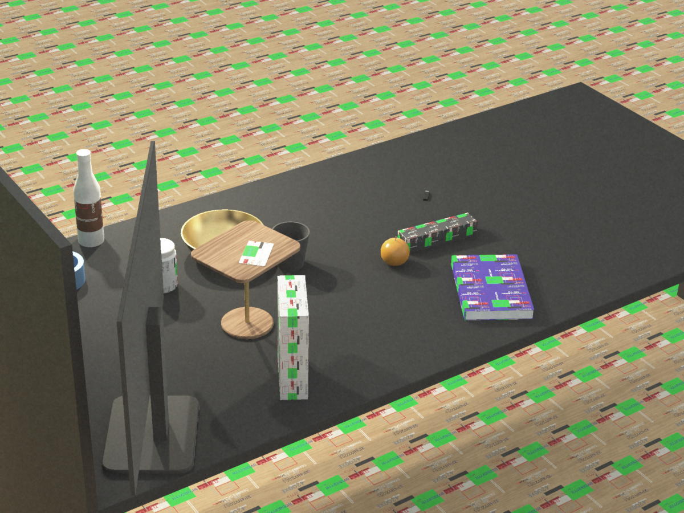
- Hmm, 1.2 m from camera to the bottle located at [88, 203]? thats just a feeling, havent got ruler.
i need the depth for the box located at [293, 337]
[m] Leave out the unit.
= 2.7
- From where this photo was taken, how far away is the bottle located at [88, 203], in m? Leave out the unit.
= 3.2
